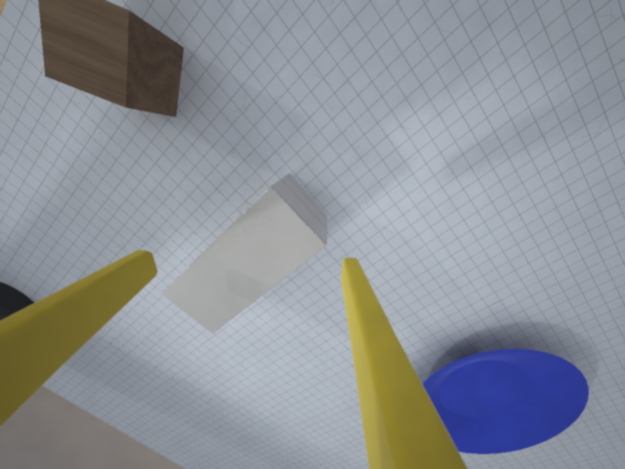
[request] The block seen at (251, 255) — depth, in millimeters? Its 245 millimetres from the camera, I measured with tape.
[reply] 245
